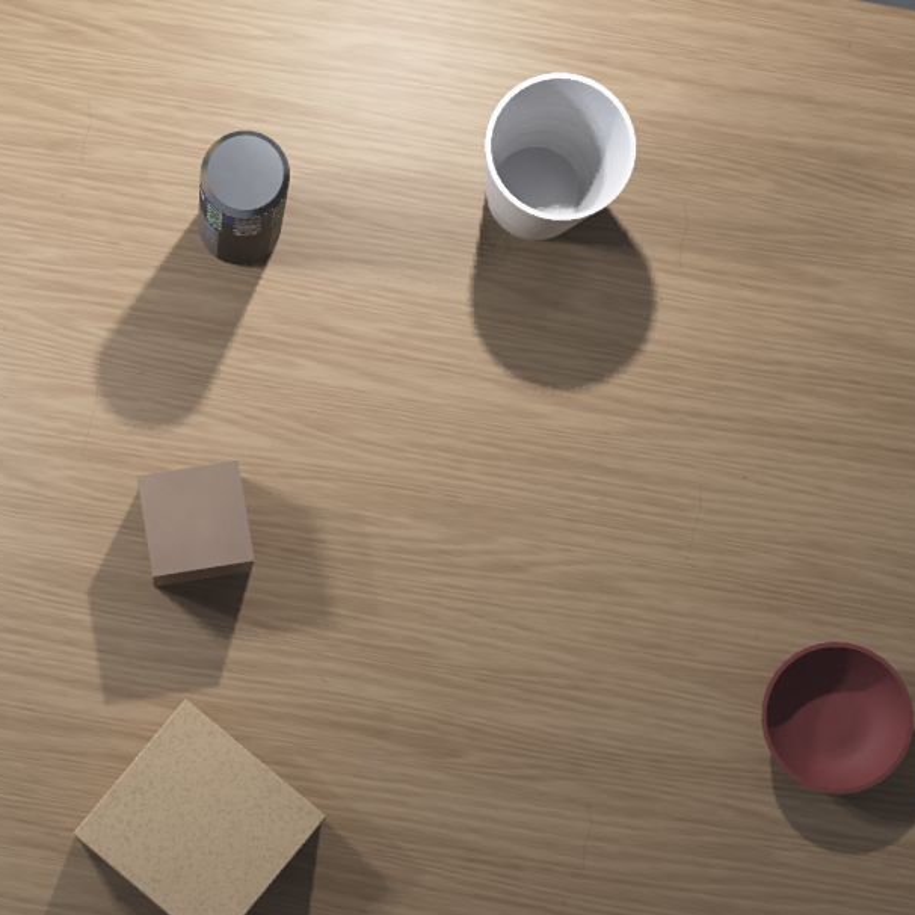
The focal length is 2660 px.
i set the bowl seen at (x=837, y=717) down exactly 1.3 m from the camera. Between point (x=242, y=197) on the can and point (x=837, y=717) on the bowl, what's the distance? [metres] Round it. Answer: 0.4 m.
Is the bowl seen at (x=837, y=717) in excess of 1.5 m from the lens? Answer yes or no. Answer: No.
